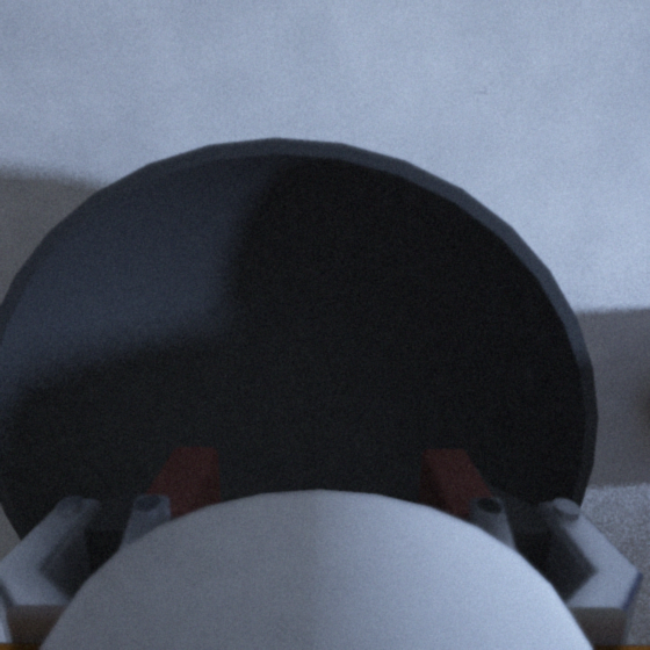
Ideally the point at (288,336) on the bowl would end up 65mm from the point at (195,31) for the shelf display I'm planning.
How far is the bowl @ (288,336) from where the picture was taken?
I'd estimate 131mm.
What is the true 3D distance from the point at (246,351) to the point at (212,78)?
Close to 80mm.
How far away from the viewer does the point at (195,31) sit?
Approximately 111mm.
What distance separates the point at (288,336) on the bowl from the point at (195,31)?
roughly 89mm
